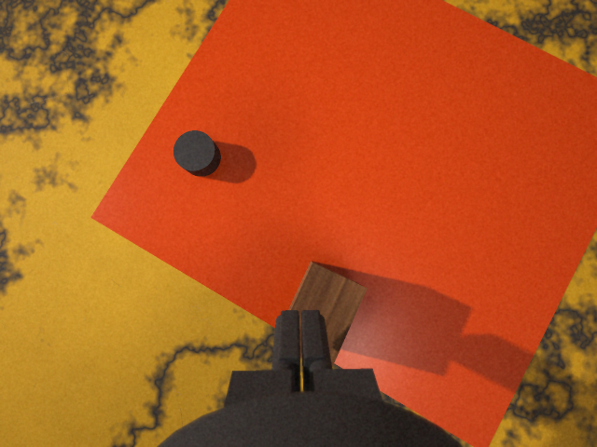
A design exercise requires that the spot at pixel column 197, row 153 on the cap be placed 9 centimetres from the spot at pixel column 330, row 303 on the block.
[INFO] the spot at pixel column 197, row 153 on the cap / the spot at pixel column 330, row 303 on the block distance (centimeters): 11
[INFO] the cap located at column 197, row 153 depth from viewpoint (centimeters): 18
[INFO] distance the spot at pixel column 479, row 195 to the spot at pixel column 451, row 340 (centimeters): 9
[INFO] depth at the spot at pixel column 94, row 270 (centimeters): 19
